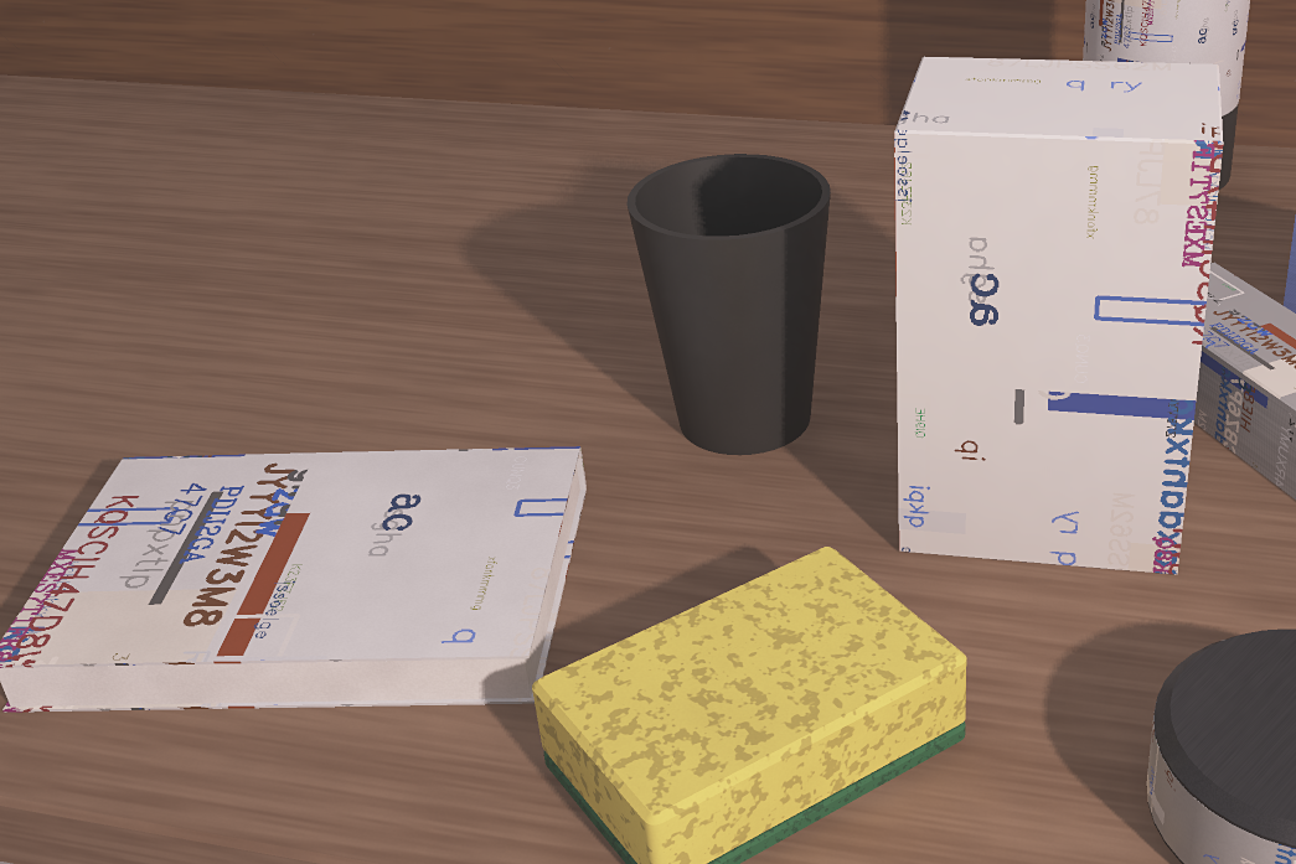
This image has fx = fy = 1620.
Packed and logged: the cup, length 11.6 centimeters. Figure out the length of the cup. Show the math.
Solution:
Physical span: about 11.6 cm (from the question)
No estimate is needed, so the answer is 11.6 cm.
